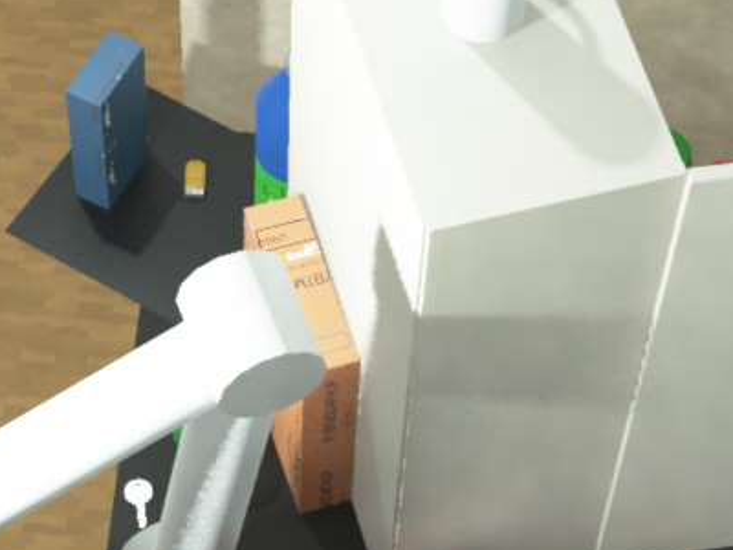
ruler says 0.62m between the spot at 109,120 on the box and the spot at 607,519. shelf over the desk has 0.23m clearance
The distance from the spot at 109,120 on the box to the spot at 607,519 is 0.62m.
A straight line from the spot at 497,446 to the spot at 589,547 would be 0.28m long.
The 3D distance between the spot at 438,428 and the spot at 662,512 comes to 0.33m.
